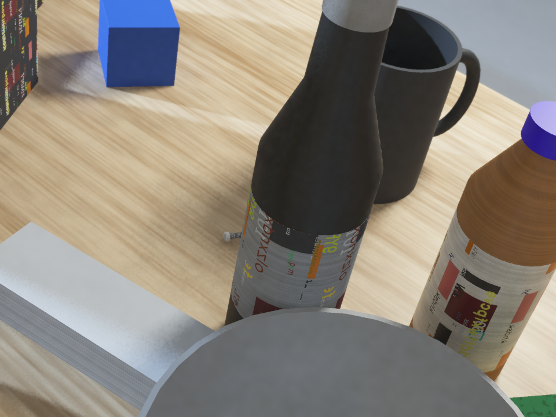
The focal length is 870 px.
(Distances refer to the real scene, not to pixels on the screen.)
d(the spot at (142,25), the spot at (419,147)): 220 millimeters
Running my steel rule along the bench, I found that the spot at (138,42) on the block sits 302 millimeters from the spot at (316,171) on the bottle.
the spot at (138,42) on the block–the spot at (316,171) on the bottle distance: 302 millimeters
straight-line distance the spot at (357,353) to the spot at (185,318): 93 millimeters
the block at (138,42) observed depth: 639 millimeters
